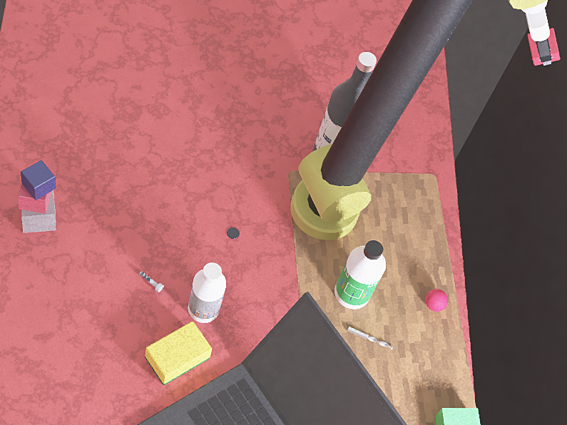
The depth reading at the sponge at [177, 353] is 5.7 ft.
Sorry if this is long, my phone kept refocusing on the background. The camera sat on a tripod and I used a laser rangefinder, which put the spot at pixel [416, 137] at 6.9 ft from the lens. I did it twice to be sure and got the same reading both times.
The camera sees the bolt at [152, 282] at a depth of 6 ft.
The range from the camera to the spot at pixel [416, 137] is 6.9 ft.
